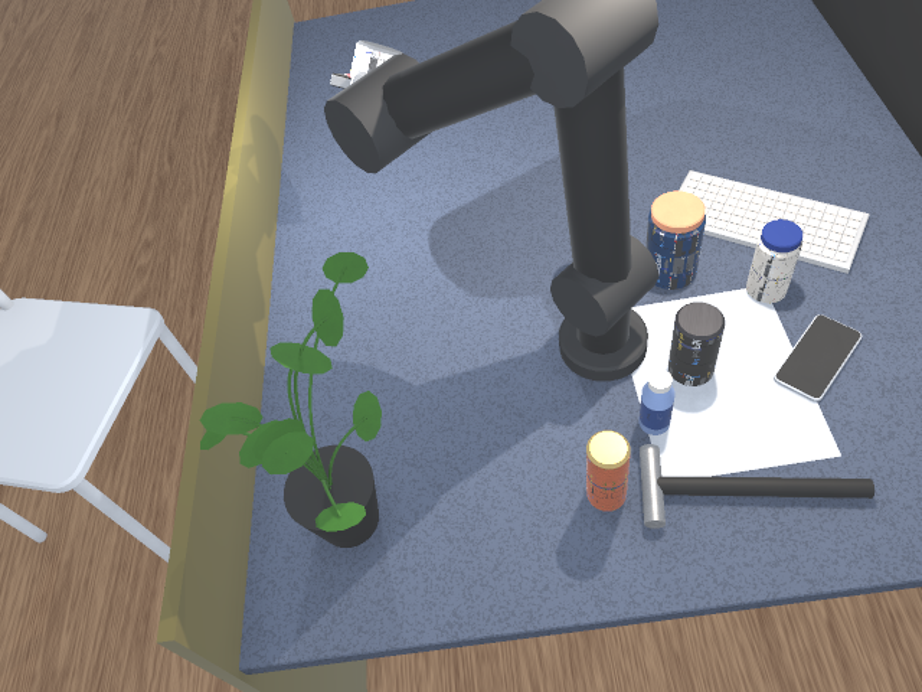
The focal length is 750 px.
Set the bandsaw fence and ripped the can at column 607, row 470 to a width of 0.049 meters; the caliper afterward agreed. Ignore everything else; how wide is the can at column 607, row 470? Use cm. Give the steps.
Real size ~ 4.9 cm (from the question)
No estimate is needed, so the answer is 4.9 cm.
